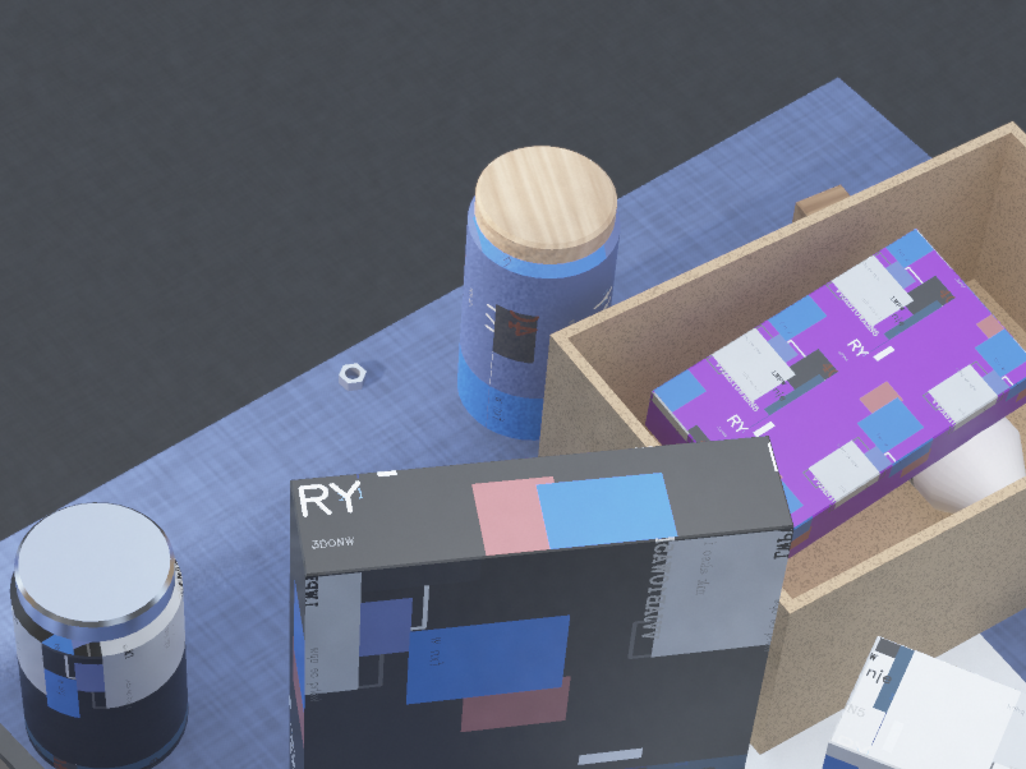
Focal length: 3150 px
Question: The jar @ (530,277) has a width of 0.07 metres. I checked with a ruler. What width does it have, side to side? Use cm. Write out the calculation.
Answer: Actual size = 7.0 cm (given)
There's nothing to calculate: the width is 7.0 cm.
